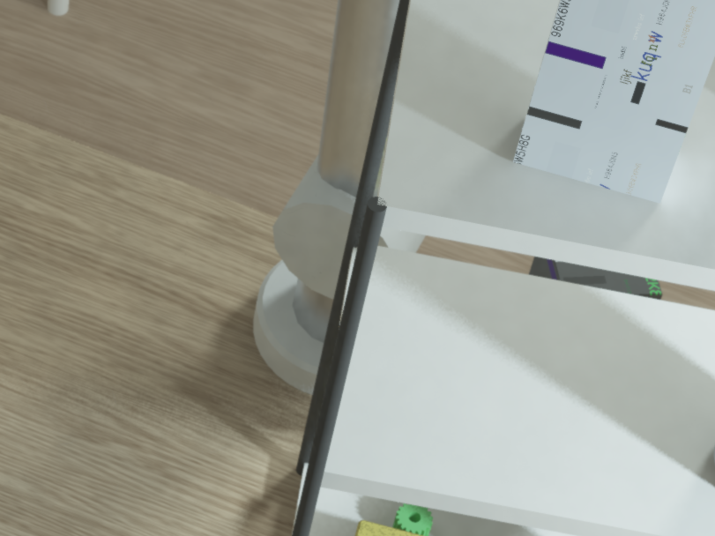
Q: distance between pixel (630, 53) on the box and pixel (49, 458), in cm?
The distance is about 73 cm.
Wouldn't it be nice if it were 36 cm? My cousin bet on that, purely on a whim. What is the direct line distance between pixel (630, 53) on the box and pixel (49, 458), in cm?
Close to 73 cm.
